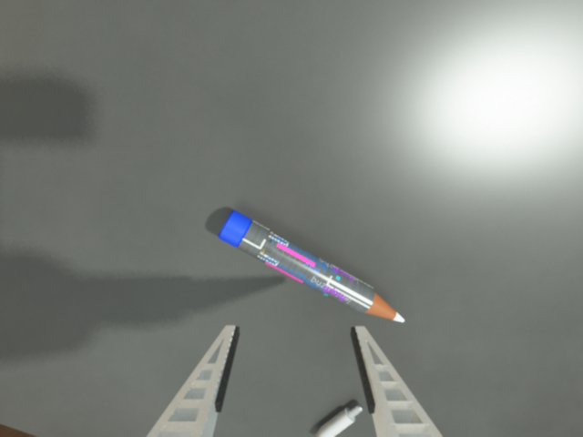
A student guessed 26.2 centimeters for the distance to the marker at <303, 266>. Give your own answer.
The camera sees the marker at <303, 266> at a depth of 16.7 centimeters.
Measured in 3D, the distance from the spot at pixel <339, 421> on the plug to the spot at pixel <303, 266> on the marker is 13.4 centimeters.
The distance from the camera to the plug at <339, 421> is 21.9 centimeters.
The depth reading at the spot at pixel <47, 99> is 15.5 centimeters.
